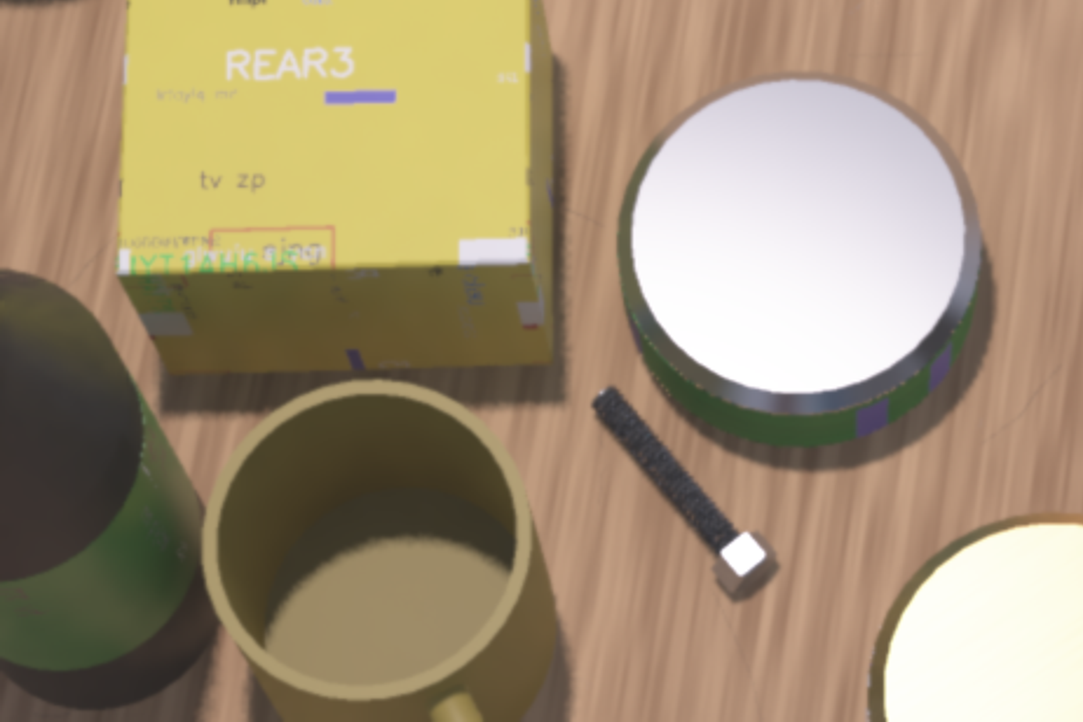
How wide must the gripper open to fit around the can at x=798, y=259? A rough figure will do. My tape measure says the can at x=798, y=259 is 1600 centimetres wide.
1600 centimetres can't be right. It looks like about 8 centimetres.
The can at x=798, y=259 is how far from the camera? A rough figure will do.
88 centimetres
